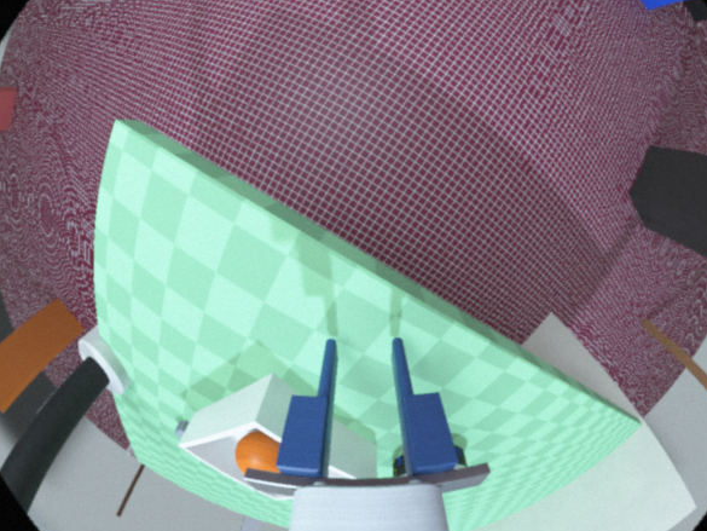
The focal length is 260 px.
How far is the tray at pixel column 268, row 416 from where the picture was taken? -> 16.1cm.
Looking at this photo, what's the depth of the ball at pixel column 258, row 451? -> 18.8cm.
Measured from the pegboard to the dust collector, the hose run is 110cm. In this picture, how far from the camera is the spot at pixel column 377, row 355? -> 18cm.
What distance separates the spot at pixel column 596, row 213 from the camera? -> 69.2cm.
